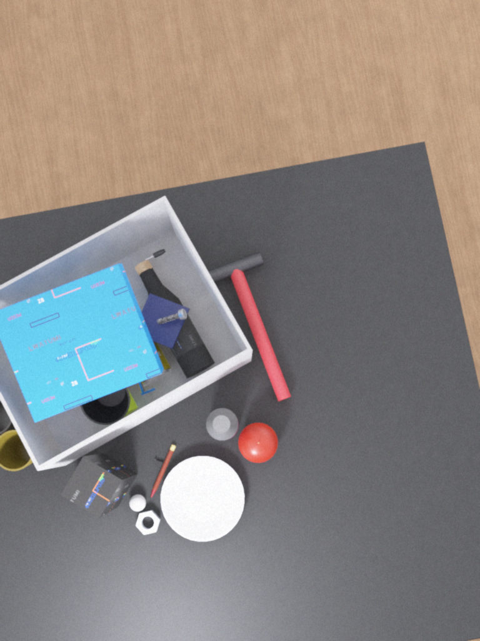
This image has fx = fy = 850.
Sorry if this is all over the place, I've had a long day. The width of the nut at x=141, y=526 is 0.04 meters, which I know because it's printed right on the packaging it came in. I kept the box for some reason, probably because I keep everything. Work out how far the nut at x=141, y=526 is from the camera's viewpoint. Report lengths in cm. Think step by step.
True span = 4.0 cm (given)
Edge pixels: (136, 525), (160, 519)
Apparent span = √((160 − 136)² + (525 − 519)²) = 25 px
Distance = focal length × true span / apparent span = 850 × 4.0 / 25 = 136.0 cm
